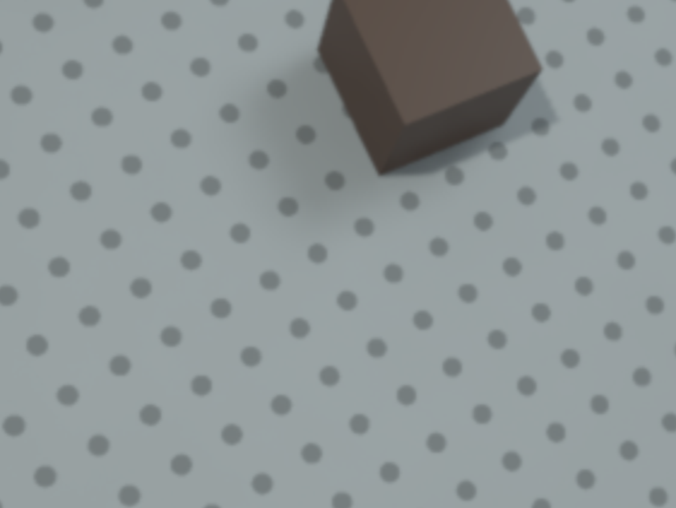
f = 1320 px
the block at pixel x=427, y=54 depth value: 30 centimetres
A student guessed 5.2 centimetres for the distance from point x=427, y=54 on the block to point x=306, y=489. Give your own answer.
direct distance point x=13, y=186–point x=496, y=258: 11.6 centimetres
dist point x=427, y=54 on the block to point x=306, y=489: 10.3 centimetres
